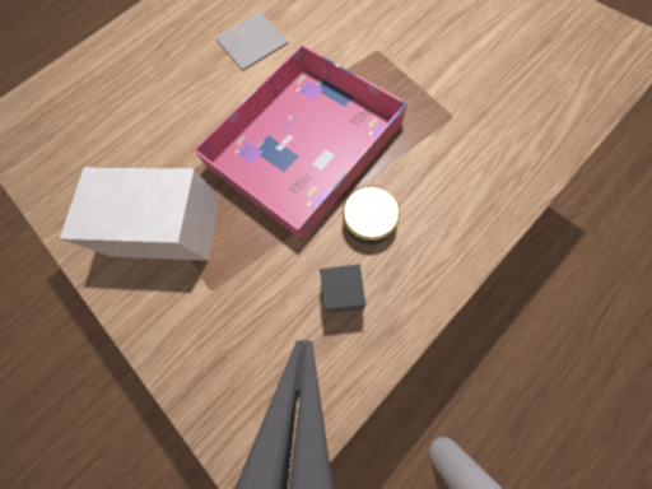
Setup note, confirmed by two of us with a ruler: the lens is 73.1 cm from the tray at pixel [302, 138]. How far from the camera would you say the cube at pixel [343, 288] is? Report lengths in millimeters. 541 mm
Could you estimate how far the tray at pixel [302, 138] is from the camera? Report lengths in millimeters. 731 mm
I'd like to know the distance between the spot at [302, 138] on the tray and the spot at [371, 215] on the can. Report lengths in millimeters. 281 mm
